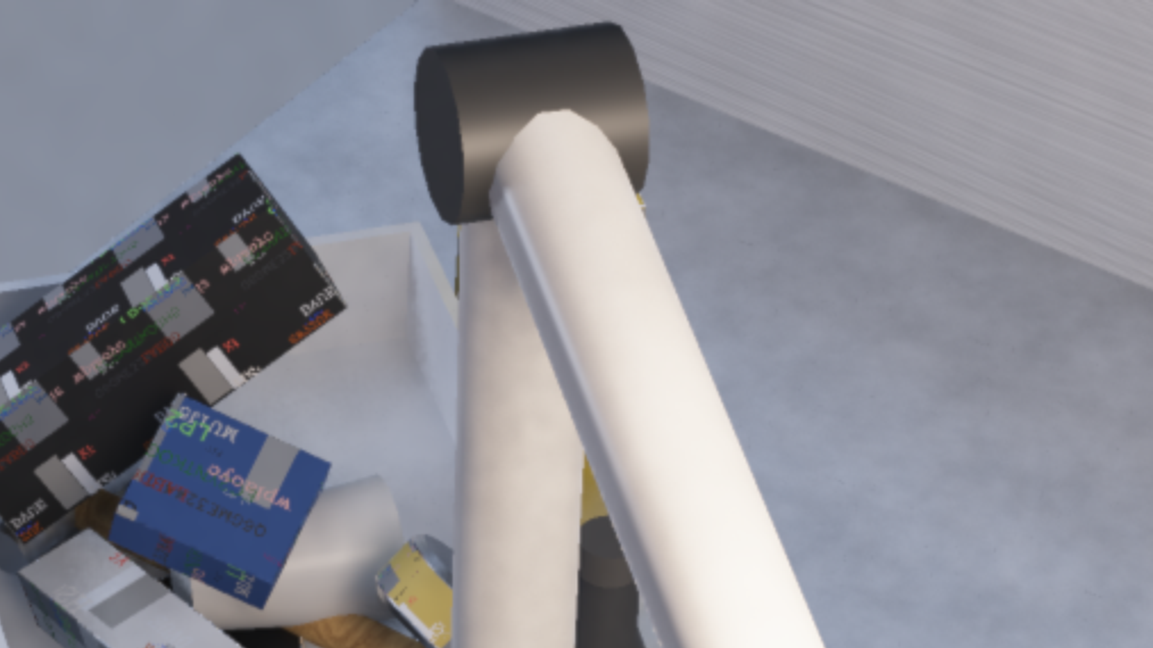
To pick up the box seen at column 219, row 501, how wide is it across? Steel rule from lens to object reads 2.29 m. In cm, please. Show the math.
Depth ≈ 229.0 cm (your figure)
Edge pixels: (142, 465), (297, 537)
Apparent span = √((297 − 142)² + (537 − 465)²) = 171 px
Focal length ≈ 4310 px
Actual span = depth × apparent span ÷ focal length = 229.0 × 171 ÷ 4310 = 9.1 cm
